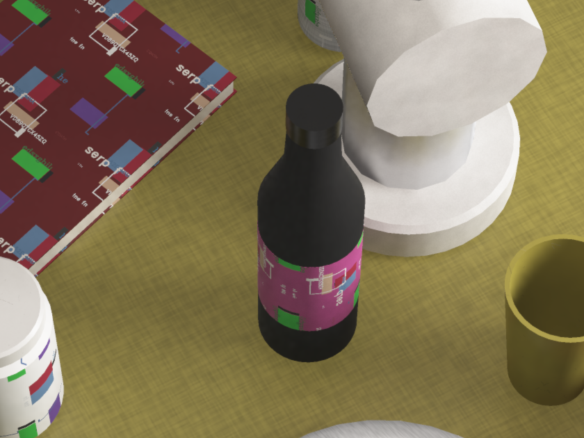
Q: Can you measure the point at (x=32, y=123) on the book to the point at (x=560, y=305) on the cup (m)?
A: Approximately 0.35 m.
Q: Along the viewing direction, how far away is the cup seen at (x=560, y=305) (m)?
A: It's roughly 1.38 m from the lens.
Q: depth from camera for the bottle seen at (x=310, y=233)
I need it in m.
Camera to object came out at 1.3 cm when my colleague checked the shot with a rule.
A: About 1.28 m, going by the photo. Is 1.3 cm a typo?
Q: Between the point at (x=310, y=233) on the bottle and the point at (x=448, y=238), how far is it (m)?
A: It's about 0.17 m.
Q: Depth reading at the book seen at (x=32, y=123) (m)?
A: Roughly 1.47 m from the viewpoint.
